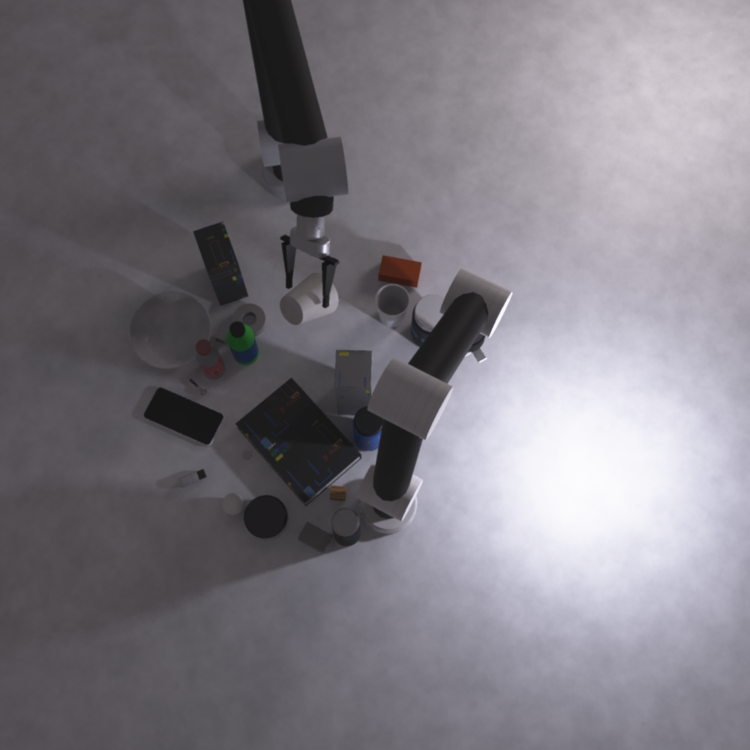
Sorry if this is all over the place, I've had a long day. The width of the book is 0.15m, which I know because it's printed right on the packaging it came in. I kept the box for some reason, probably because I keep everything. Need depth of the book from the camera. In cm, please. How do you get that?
Real size = 15.0 cm (your figure)
Endpoints: (270, 465), (326, 416)
Apparent size = sqrt((326 - 270)**2 + (465 - 416)**2) = 74 px
Focal length ~ 960 px
Depth = focal length * real size / apparent size = 960 * 15.0 / 74 = 194.6 cm
